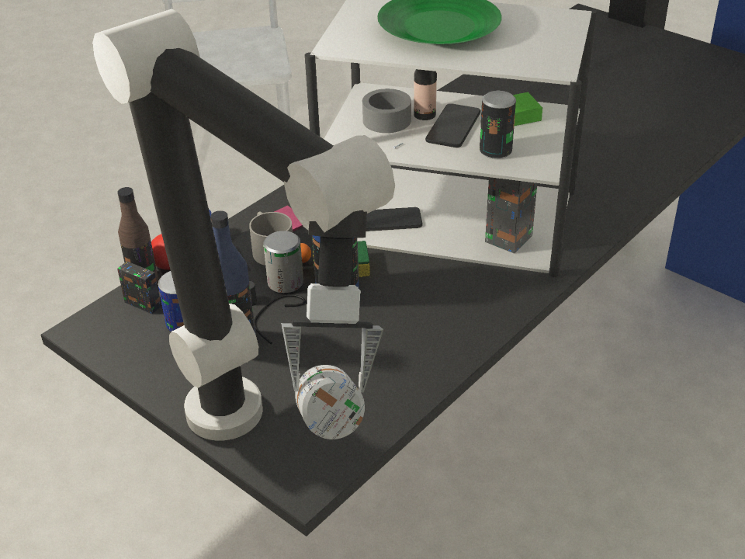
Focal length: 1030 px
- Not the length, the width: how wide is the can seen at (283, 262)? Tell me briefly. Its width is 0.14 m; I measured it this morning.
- 0.14 m wide.
